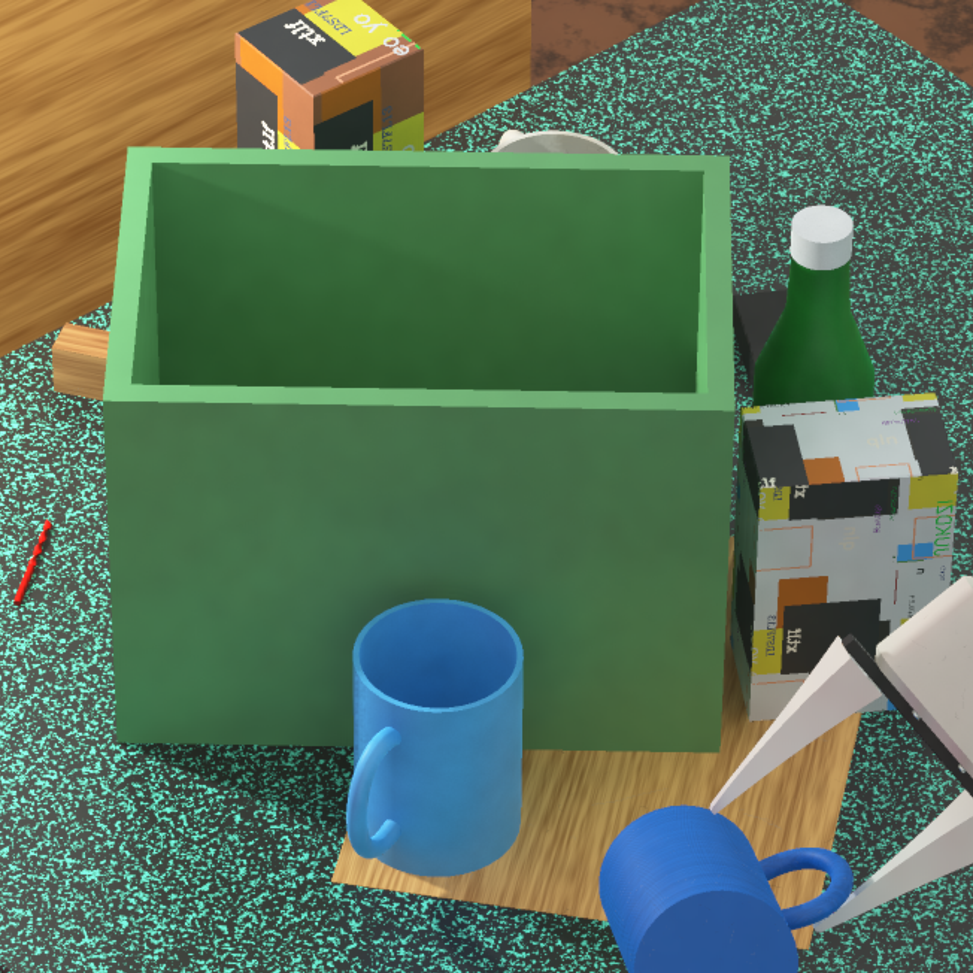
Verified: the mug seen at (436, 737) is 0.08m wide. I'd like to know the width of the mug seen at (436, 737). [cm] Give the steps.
Actual size = 8.0 cm (as stated)
There's nothing to calculate: the width is 8.0 cm.
